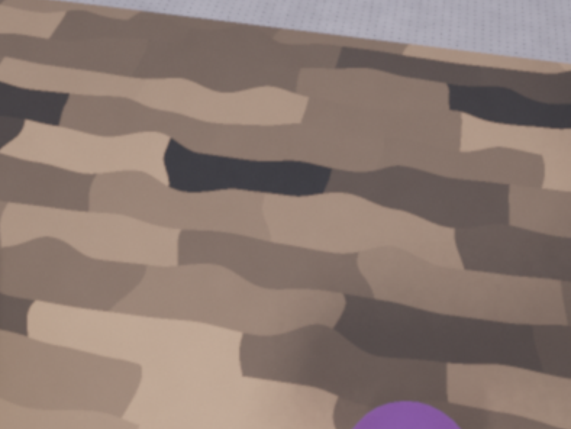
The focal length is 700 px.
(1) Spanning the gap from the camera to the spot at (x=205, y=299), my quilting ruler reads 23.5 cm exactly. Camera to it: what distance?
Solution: 23.5 cm, as you mentioned.
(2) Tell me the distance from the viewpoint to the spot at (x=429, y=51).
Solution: The depth is 32.9 cm.
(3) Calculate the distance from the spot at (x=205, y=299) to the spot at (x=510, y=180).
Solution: I get 12.8 cm.
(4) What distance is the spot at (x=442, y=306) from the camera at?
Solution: That's 23.2 cm.
